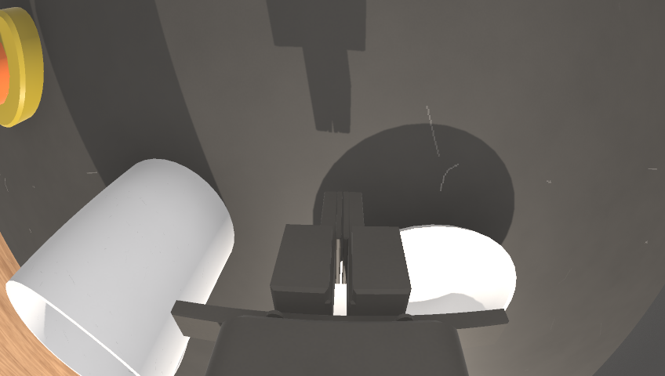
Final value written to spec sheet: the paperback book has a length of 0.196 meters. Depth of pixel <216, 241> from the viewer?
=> 0.161 meters
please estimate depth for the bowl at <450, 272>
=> 0.183 meters
